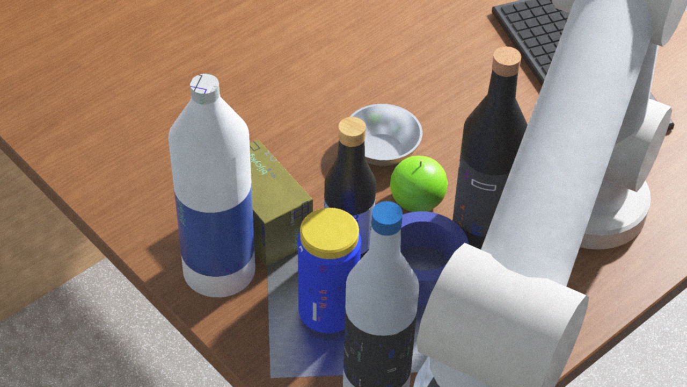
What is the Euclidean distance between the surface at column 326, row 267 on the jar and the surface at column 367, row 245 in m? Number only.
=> 0.14
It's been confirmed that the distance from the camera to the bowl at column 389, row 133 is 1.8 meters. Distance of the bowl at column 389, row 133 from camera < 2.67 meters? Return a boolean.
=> true
